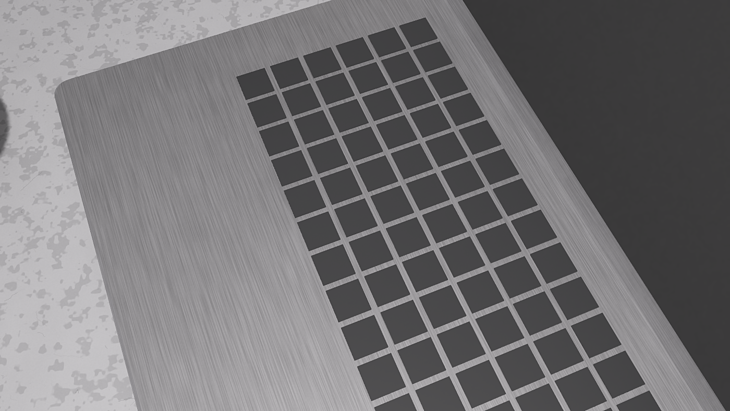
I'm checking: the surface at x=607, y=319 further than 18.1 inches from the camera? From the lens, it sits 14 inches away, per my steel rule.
Nope.
